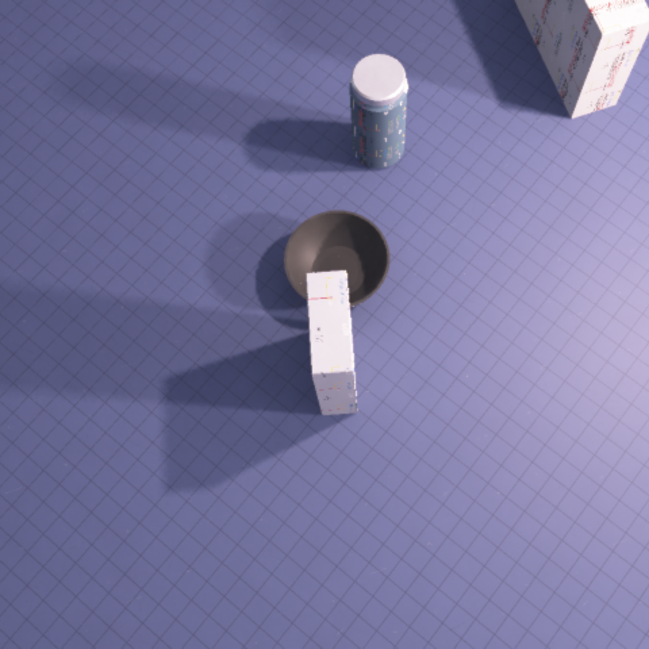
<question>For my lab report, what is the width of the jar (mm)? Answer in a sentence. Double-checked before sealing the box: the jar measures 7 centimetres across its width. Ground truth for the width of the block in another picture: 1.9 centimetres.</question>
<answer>The jar has a width of 70 mm.</answer>
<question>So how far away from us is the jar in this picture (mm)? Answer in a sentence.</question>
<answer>The range from the camera to the jar is 1153 mm.</answer>
